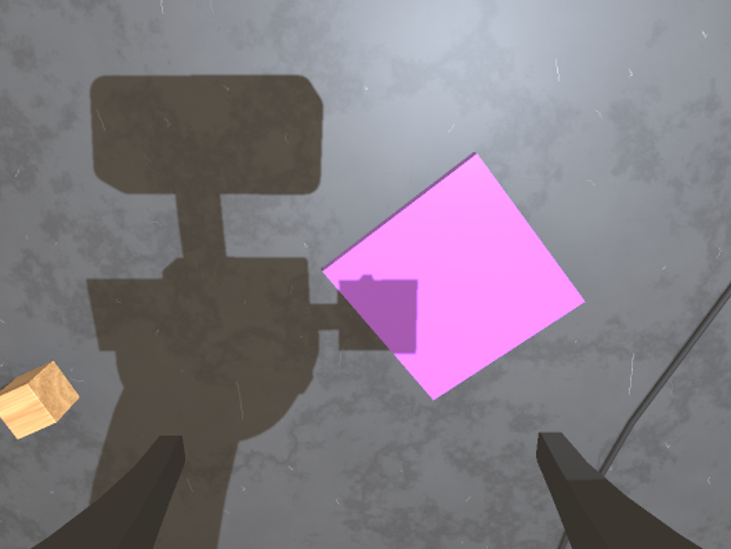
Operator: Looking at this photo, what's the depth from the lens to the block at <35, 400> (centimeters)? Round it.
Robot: 32 centimeters, roughly.
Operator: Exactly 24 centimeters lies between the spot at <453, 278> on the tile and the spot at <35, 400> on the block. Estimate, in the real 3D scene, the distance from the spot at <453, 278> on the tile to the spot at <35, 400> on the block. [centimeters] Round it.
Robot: Straight line: 24 centimeters.
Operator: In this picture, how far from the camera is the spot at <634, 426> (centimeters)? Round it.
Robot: 34 centimeters from the camera.
